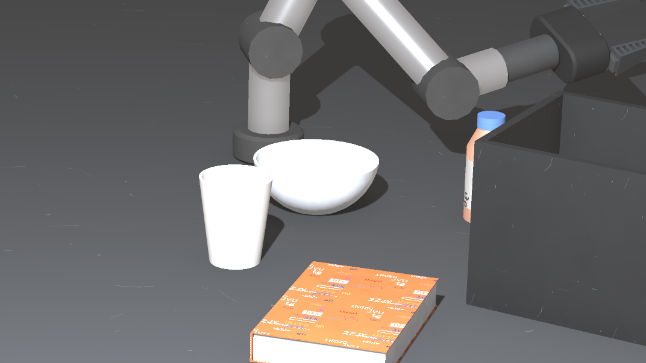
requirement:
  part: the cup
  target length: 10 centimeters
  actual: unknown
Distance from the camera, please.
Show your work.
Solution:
Real size ≈ 11.1 cm
Edges: (235, 164), (235, 269)
Size in the image = 269 - 164 = 105 px
Focal length ≈ 2230 px
Distance from the camera = focal length * real size / size in the image = 2230 * 11.1 / 105 = 235.7 cm
